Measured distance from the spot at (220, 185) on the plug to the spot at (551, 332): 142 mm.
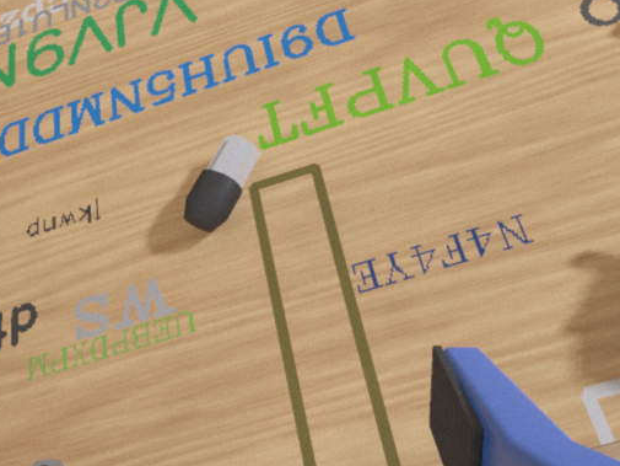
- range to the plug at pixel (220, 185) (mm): 264
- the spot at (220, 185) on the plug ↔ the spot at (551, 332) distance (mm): 142
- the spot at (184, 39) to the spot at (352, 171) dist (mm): 127
